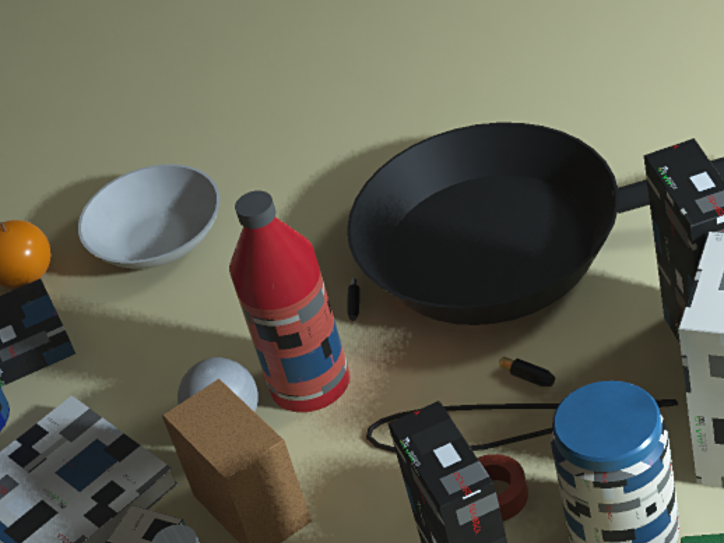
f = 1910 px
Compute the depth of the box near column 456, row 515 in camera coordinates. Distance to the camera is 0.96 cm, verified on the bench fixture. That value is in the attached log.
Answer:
I think there's been a mix-up: it looks like 128 cm, not 0.96 cm.
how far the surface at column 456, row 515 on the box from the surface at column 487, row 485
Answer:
3 cm
